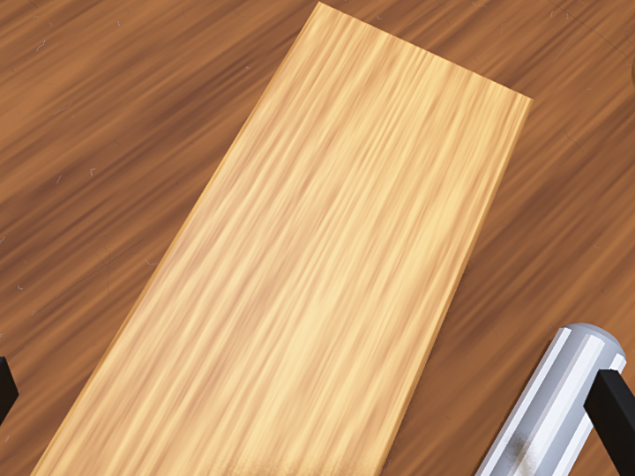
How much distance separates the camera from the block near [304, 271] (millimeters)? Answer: Around 100 millimeters.
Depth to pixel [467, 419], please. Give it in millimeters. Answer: Around 170 millimeters.
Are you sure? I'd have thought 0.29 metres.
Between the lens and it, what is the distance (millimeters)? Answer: Around 170 millimeters.
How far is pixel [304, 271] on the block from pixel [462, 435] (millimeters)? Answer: Around 100 millimeters.
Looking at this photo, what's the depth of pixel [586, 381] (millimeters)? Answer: Around 156 millimeters.
